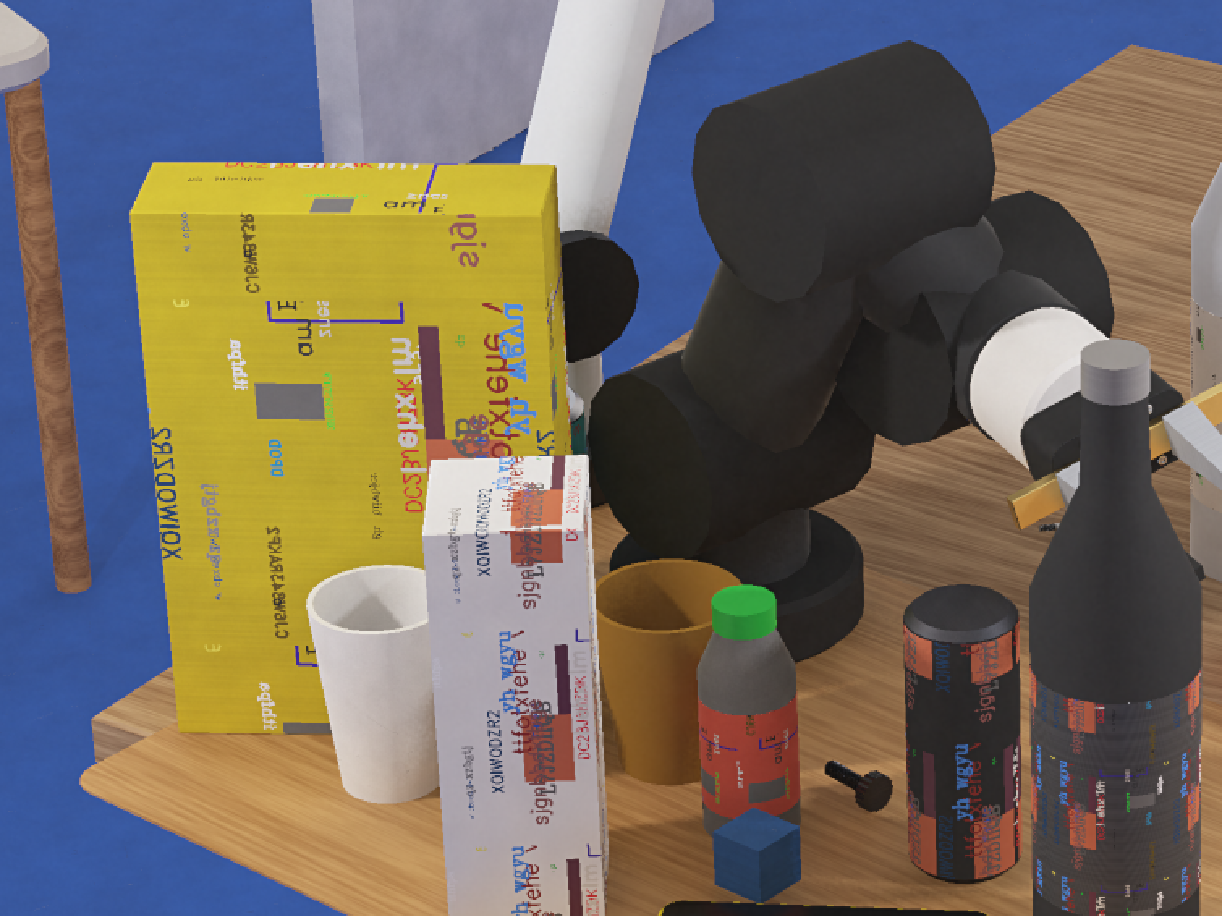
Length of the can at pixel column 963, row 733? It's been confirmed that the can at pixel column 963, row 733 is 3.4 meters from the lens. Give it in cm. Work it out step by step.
Depth = 340.0 cm (as stated)
Edge pixels: (960, 584), (965, 882)
Size in the image = √((965 - 960)² + (882 - 584)²) = 298 px
Focal length ≈ 5370 px
Actual size = depth · size in the image / focal length = 340.0 · 298 / 5370 = 18.9 cm
